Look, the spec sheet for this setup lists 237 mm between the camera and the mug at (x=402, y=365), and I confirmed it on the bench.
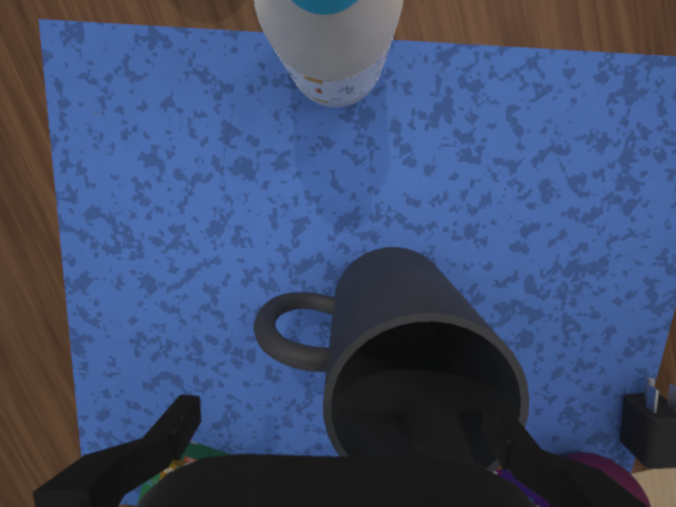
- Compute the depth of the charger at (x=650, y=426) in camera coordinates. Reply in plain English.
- 234 mm.
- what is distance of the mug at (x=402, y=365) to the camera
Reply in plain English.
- That's 237 mm.
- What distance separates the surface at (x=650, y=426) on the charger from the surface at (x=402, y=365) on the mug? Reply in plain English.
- It comes to 153 mm.
